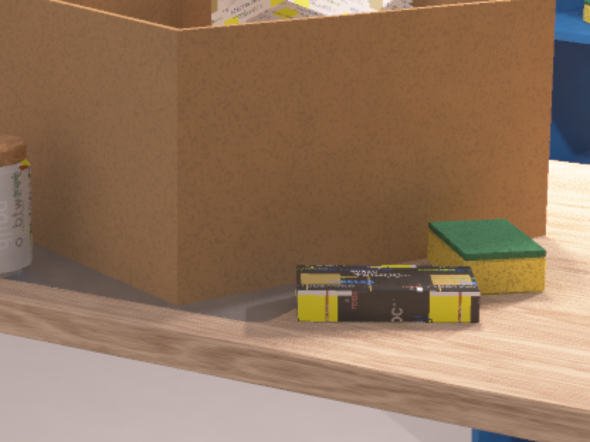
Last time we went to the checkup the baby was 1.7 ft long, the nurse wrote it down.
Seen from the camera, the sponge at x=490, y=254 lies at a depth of 5.3 ft.
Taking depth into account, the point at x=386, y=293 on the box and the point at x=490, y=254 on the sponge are 0.4 ft apart.
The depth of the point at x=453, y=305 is 5 ft.
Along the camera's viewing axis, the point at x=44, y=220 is 5.7 ft out.
